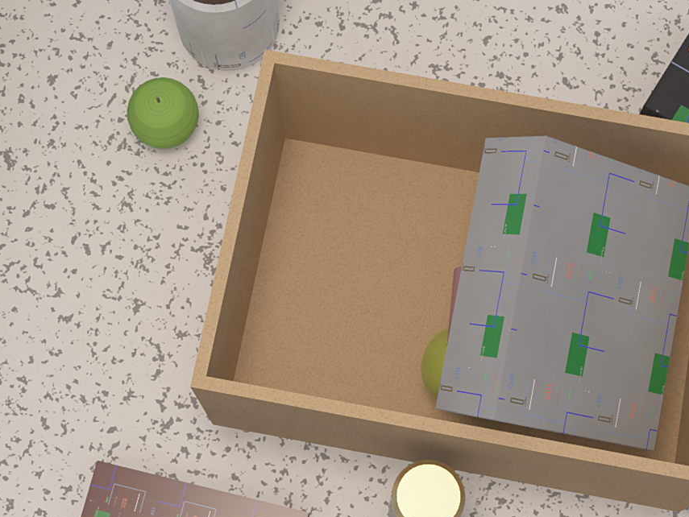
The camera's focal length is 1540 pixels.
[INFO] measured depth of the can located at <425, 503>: 109.5 cm
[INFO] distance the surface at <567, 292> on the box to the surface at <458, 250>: 21.2 cm
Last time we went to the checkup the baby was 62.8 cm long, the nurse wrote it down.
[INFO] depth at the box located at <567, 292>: 107.9 cm
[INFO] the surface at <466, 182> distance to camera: 129.5 cm
